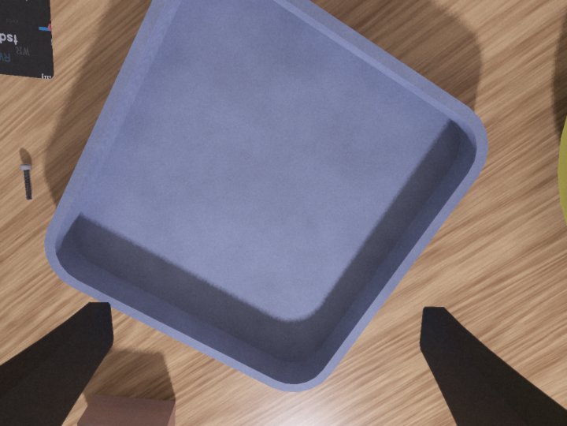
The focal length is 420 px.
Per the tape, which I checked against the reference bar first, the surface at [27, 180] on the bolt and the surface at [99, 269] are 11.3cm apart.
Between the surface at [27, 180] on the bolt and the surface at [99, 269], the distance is 11.3cm.
